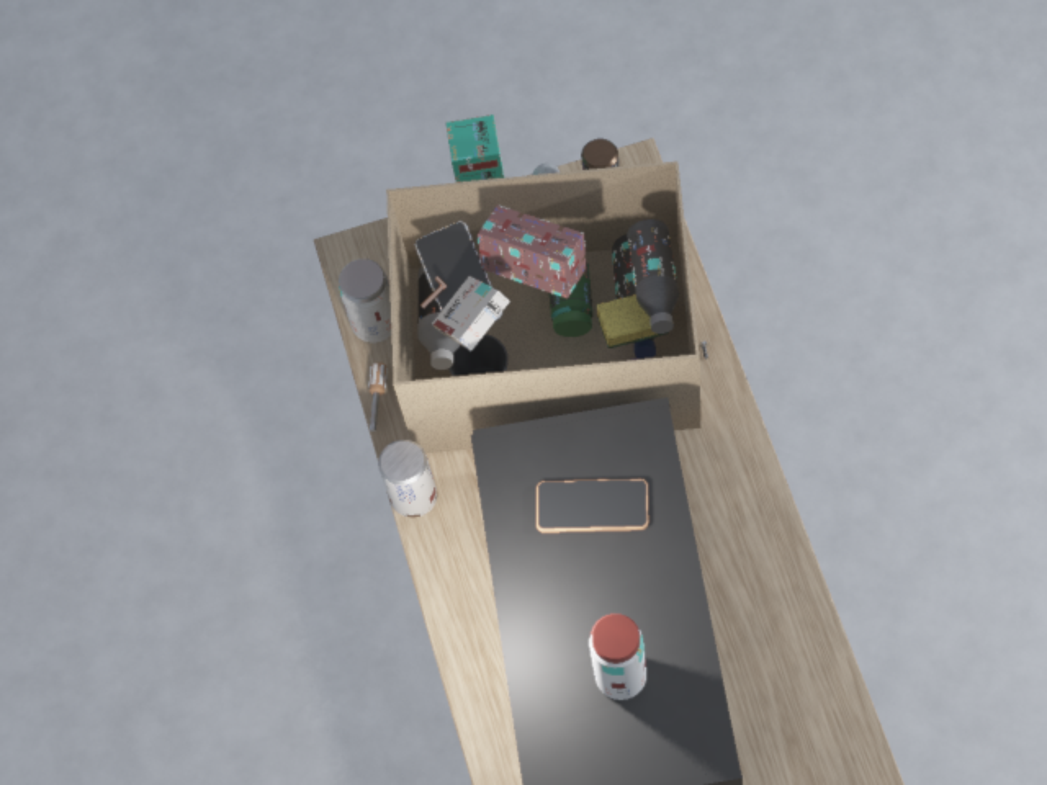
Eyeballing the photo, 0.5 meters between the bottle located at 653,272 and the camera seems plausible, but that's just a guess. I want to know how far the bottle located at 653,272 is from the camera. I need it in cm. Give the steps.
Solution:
Real span: about 5.5 cm
Edges: (633, 279), (674, 273)
Apparent span = sqrt((674 - 633)^2 + (279 - 273)^2) = 41 px
Focal length: about 2120 px
Depth = focal length * real span / apparent span = 2120 * 5.5 / 41 = 284.4 cm
